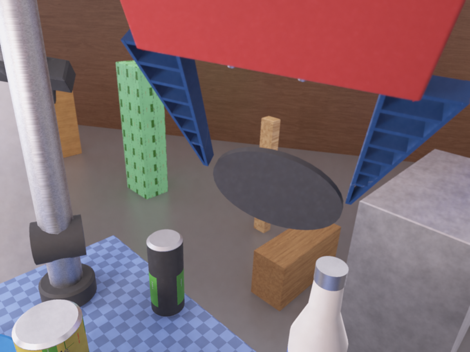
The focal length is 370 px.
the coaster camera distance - 276mm
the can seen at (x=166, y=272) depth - 539mm
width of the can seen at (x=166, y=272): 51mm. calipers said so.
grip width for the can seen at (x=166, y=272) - 51mm
